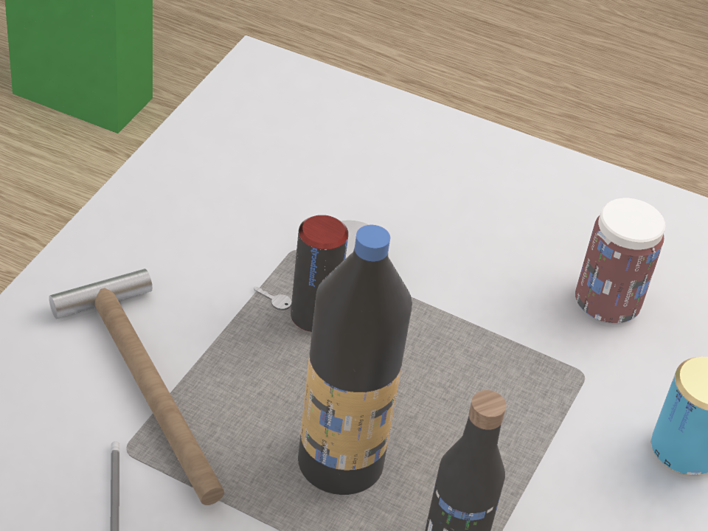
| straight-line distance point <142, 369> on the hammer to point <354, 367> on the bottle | 0.29 m |
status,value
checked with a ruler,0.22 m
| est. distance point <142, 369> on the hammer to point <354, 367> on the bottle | 0.22 m |
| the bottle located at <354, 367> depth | 0.99 m |
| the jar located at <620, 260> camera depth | 1.19 m |
